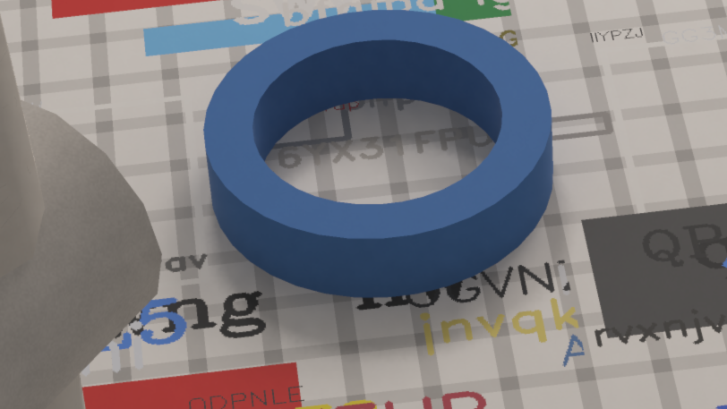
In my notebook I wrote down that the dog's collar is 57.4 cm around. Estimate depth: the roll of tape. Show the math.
Real span ≈ 10.4 cm
Edges: (208, 172), (552, 134)
Span in the image = √((552 - 208)² + (172 - 134)²) = 346 px
Focal length ≈ 3370 px
Distance from the camera = focal length · real span / span in the image = 3370 · 10.4 / 346 = 101.3 cm
